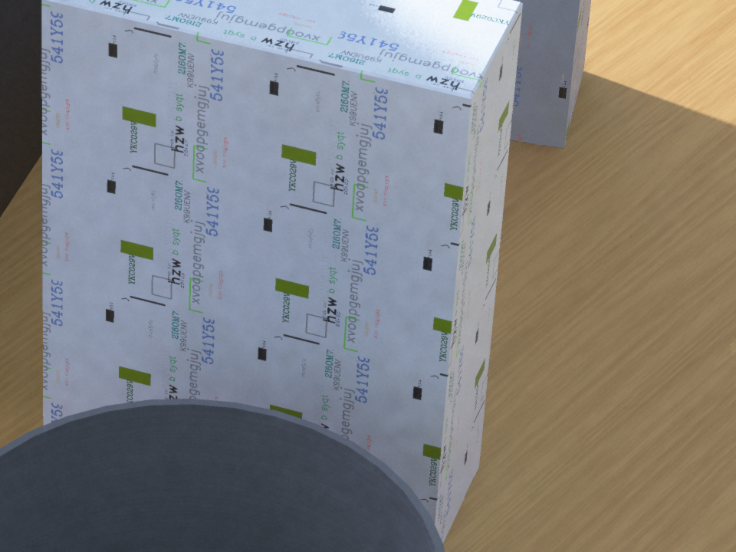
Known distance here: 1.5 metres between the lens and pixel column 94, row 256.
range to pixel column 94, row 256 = 1.5 metres
